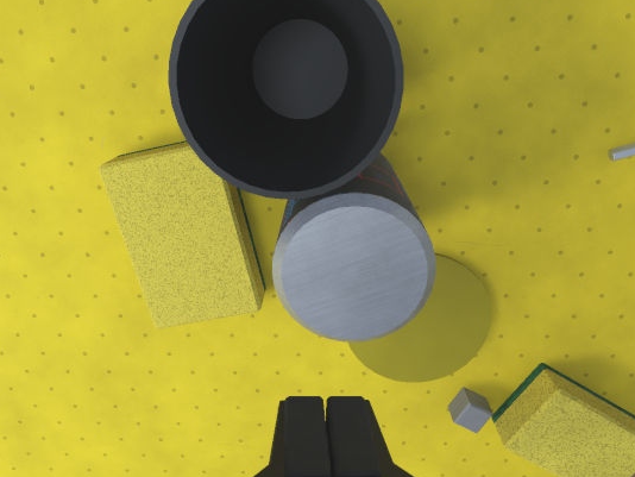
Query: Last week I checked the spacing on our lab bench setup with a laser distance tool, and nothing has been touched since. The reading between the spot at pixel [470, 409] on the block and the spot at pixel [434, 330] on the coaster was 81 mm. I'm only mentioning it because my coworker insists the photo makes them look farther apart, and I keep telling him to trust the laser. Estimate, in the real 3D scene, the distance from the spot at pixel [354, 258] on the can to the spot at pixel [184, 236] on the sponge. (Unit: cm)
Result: 18.2
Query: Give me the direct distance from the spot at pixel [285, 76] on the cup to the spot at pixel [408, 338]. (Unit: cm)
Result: 25.5
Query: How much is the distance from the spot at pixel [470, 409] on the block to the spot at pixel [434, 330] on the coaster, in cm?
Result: 8.1
